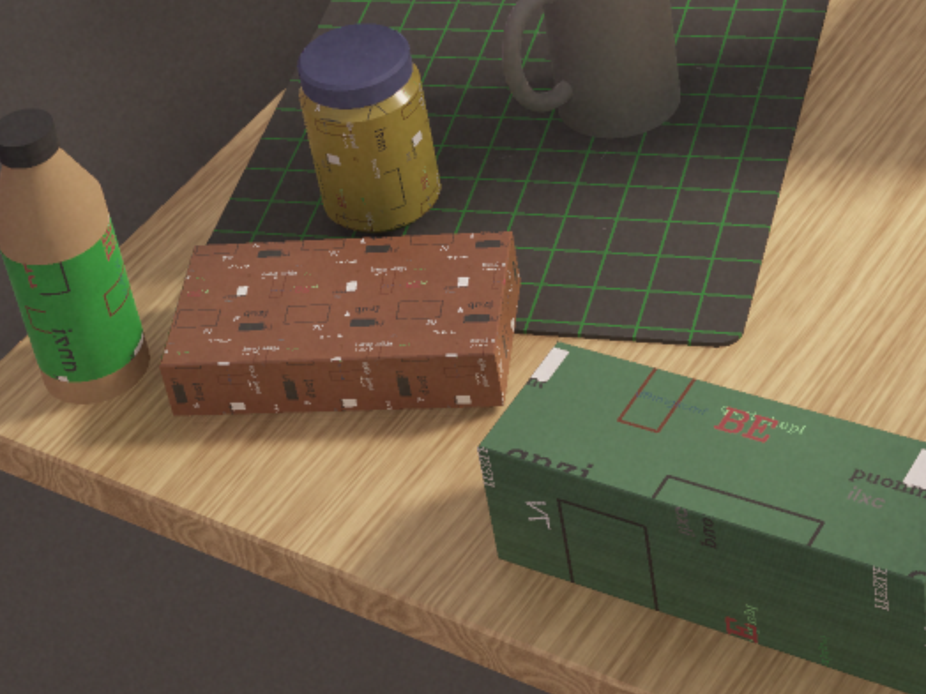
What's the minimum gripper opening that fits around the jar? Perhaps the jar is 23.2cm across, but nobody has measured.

6.1cm.

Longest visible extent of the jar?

10.7cm.

